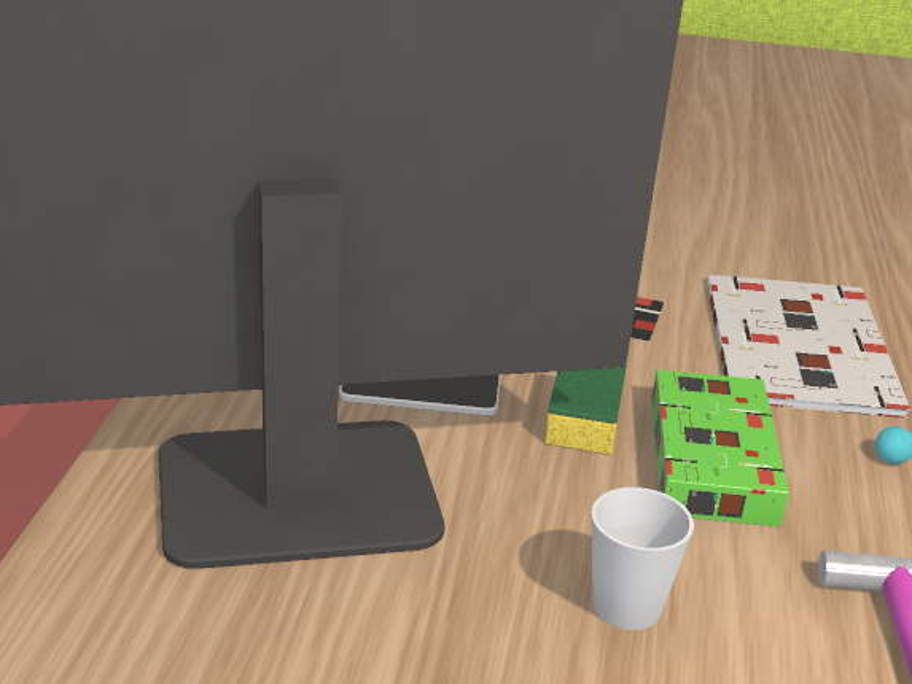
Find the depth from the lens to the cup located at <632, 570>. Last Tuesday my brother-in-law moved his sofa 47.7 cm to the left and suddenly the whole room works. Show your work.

Actual size ≈ 10.1 cm
Edge pixels: (643, 489), (643, 629)
Size in pixels = 629 - 489 = 140 px
Focal length ≈ 1310 px
Distance = focal length × actual size / size in pixels = 1310 × 10.1 / 140 = 94.5 cm
